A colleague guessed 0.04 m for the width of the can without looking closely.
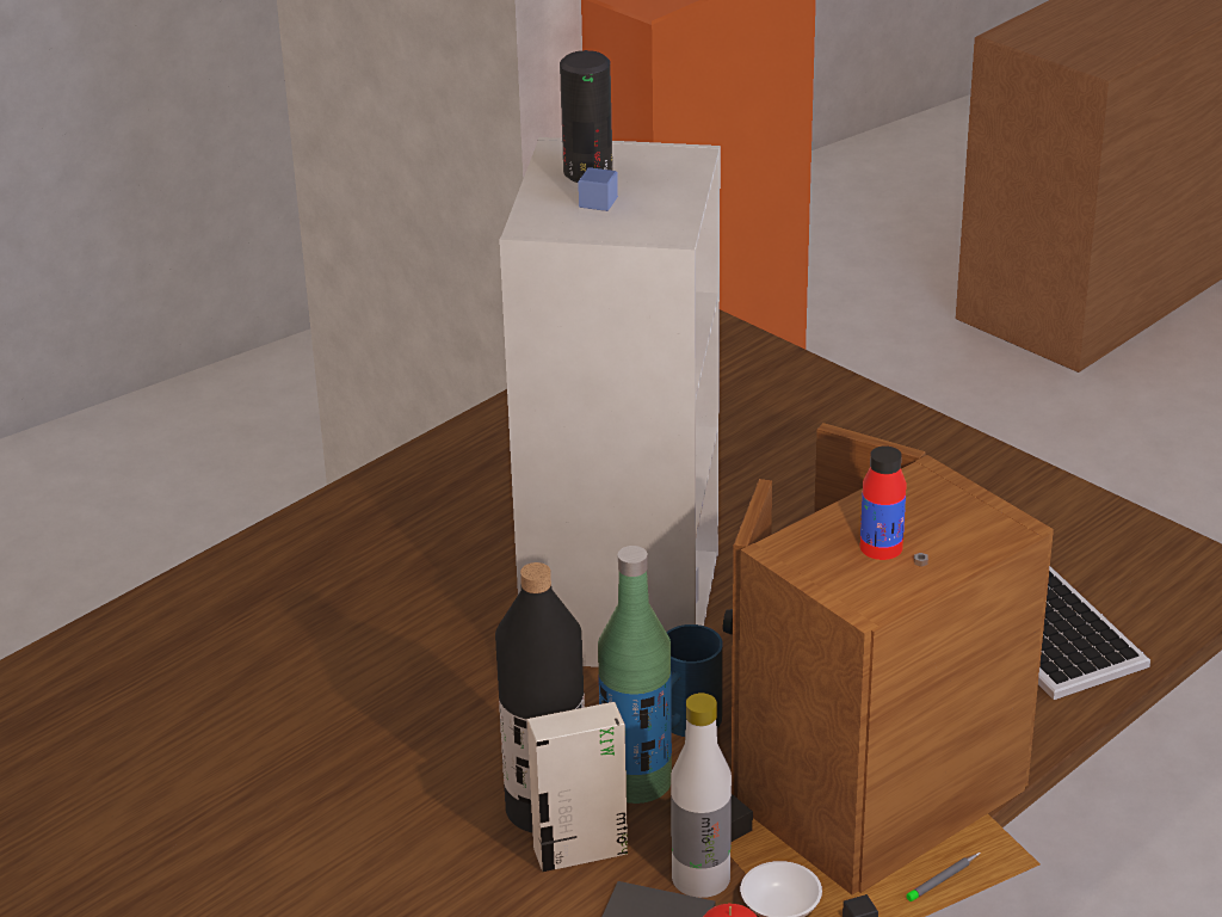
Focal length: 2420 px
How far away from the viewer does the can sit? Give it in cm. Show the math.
True size ≈ 5.1 cm
Opposite edges: (561, 116), (609, 115)
Apparent size = sqrt((609 - 561)^2 + (116 - 115)^2) = 48 px
Depth = focal length * true size / apparent size = 2420 * 5.1 / 48 = 257.1 cm
